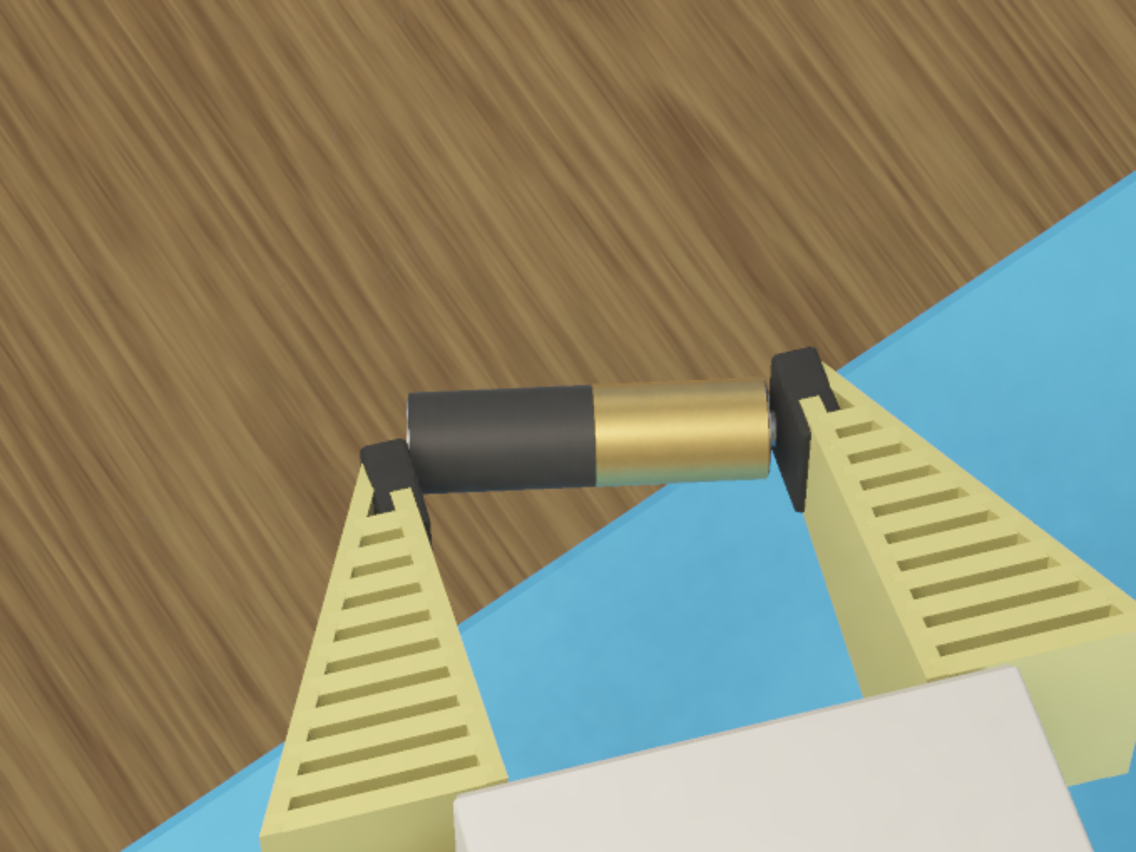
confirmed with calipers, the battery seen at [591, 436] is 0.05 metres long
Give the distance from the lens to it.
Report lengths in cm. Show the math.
Physical size = 5.0 cm, as given
Edge pixels: (409, 443), (777, 427)
Size in the image = sqrt((777 - 409)**2 + (443 - 427)**2) = 368 px
Focal length ~ 3550 px
Depth = focal length * physical size / size in the image = 3550 * 5.0 / 368 = 48.2 cm
